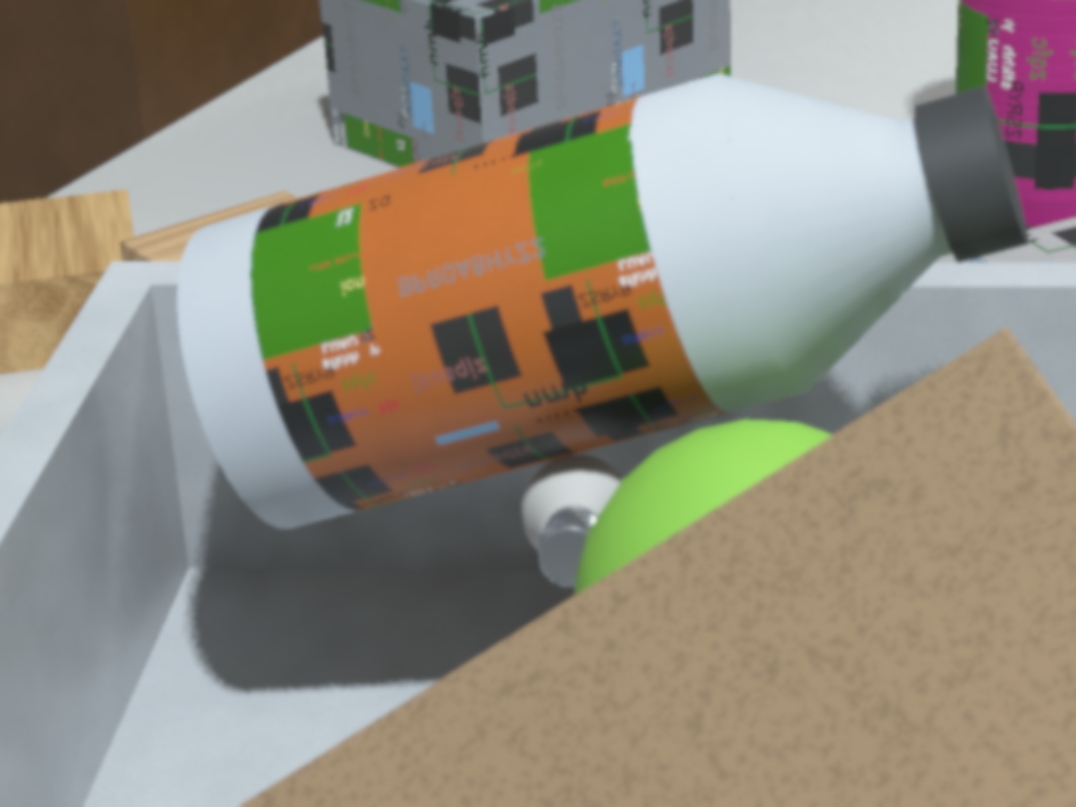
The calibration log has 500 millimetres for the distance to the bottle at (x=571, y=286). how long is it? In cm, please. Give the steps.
Depth = 50.0 cm (your figure)
Edges: (192, 395), (1010, 162)
Size in the image = sqrt((1010 - 192)^2 + (395 - 162)^2) = 851 px
Focal length: about 2380 px
Physical size = depth * size in the image / focal length = 50.0 * 851 / 2380 = 17.9 cm
